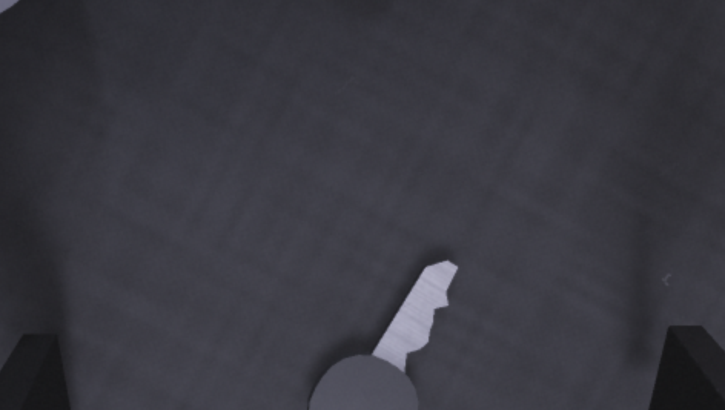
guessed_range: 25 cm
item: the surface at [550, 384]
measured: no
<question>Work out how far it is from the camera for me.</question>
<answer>14.9 cm</answer>
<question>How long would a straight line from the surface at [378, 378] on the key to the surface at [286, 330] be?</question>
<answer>1.9 cm</answer>
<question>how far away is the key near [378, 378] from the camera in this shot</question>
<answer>14.1 cm</answer>
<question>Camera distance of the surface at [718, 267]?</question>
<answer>15.2 cm</answer>
